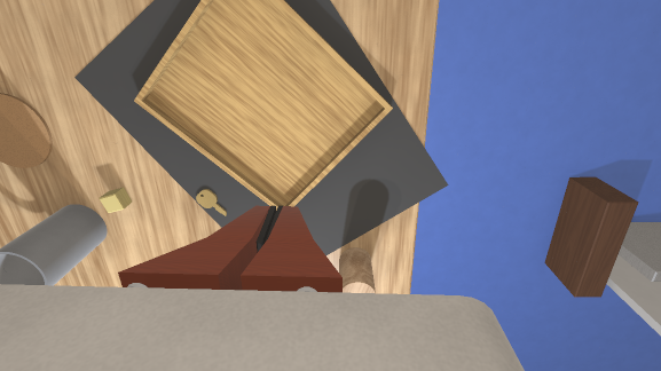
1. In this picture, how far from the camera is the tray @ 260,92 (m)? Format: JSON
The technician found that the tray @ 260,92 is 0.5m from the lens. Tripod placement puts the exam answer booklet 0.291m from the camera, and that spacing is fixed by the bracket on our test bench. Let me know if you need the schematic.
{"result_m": 0.5}
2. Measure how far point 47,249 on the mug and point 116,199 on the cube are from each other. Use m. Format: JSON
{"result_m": 0.11}
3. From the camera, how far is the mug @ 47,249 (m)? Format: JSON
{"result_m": 0.502}
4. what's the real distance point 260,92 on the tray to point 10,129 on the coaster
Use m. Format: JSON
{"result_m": 0.405}
